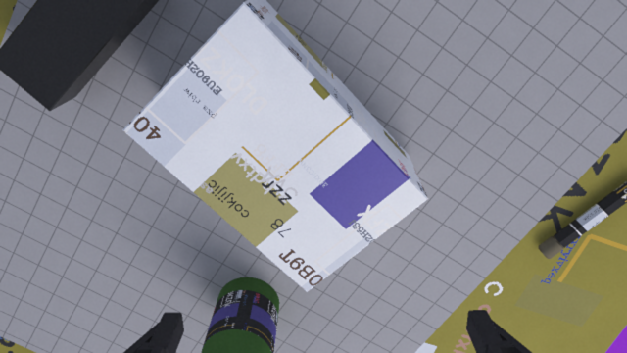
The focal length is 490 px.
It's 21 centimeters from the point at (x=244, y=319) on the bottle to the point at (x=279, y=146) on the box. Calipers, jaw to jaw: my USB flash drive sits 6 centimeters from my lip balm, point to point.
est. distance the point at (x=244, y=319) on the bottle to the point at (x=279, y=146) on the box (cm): 21
